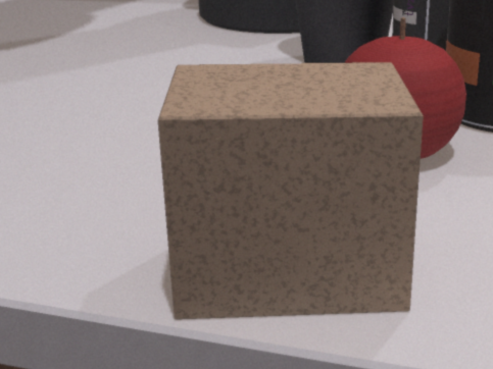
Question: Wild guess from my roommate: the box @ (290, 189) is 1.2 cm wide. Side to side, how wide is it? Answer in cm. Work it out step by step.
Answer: Distance ≈ 25.1 cm
Edges: (163, 191), (417, 189)
Apparent span = √((417 − 163)² + (191 − 189)²) = 254 px
Focal length ≈ 790 px
Actual span = distance × apparent span / focal length = 25.1 × 254 / 790 = 8.1 cm
